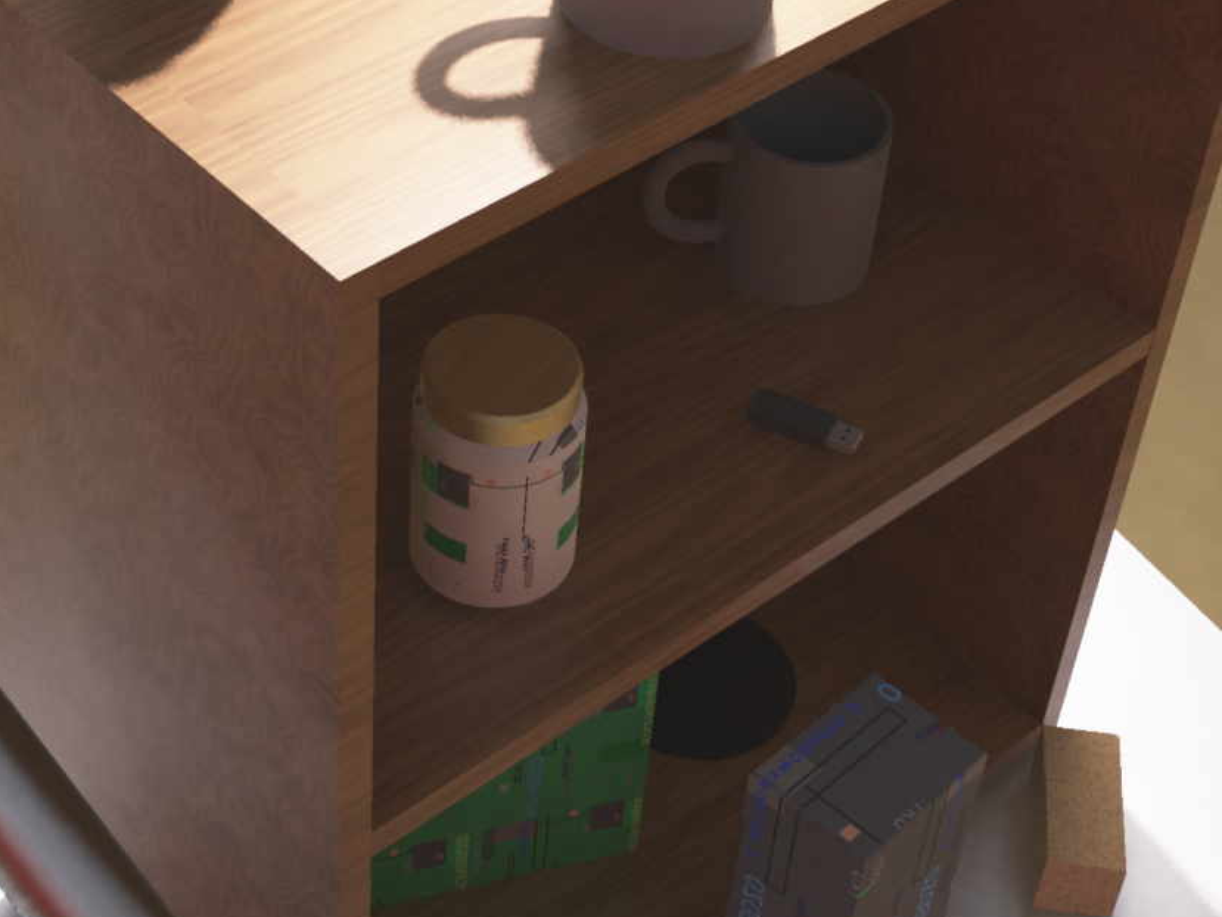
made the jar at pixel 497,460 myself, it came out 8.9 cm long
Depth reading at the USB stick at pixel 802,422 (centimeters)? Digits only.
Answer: 86.6
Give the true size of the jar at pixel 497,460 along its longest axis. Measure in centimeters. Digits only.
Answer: 8.9
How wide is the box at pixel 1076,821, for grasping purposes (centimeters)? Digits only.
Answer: 3.4
